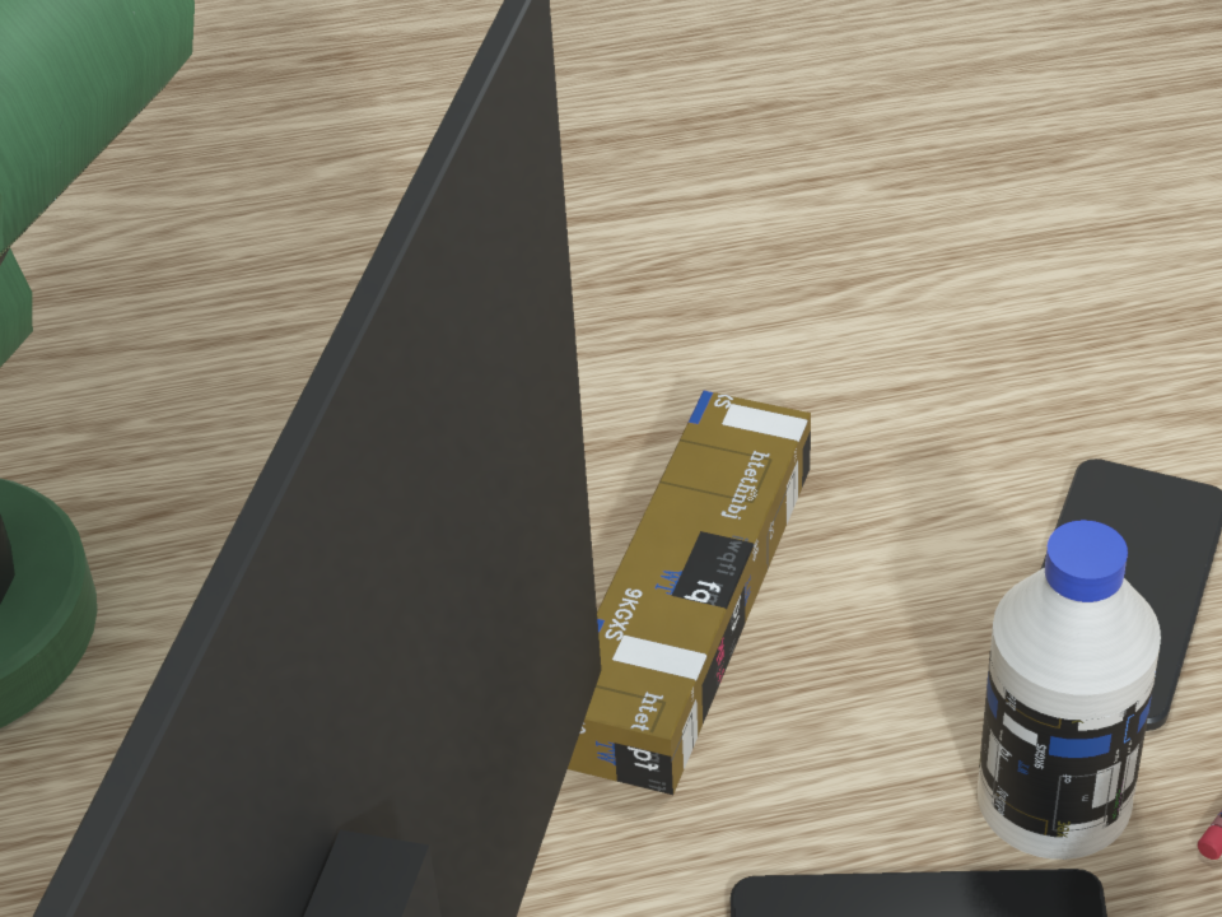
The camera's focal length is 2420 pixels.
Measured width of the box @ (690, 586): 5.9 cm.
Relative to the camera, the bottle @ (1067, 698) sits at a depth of 91.4 cm.
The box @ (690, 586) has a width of 5.9 cm.
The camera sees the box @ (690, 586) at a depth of 103.7 cm.
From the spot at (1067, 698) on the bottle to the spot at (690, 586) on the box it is 19.6 cm.
